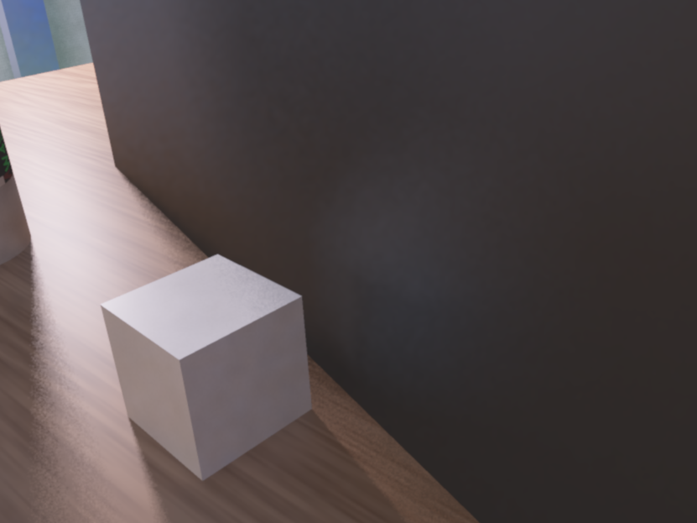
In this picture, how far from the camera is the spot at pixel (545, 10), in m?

Its depth is about 0.136 m.

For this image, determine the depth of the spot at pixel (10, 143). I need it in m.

0.582 m from the camera.

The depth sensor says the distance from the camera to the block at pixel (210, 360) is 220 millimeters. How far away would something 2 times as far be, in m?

Going by the figure you gave, it's 0.44 m.

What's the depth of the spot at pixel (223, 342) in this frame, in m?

0.222 m from the camera.

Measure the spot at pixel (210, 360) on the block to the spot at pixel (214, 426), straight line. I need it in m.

I get 0.025 m.

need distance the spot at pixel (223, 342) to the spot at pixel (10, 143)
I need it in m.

It comes to 0.449 m.

